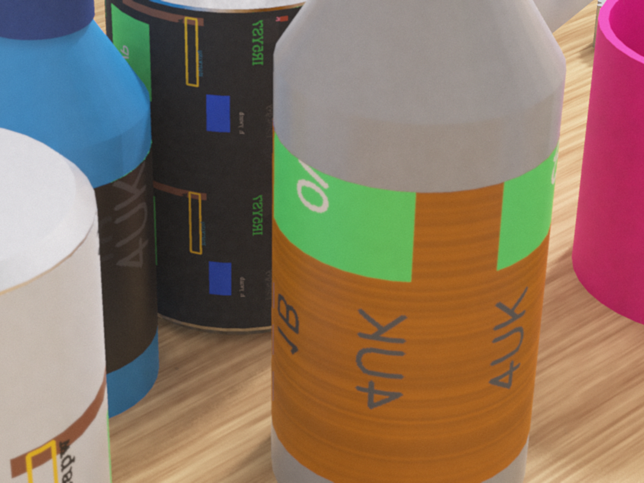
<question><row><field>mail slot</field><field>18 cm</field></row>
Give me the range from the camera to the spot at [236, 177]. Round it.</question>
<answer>49 cm, roughly.</answer>
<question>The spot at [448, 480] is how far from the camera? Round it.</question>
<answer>Somewhere near 43 cm.</answer>
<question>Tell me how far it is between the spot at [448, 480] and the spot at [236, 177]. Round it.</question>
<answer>Roughly 11 cm.</answer>
